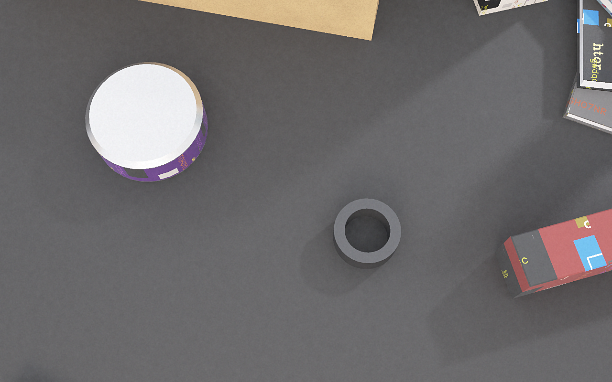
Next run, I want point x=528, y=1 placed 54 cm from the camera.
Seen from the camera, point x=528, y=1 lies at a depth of 57 cm.
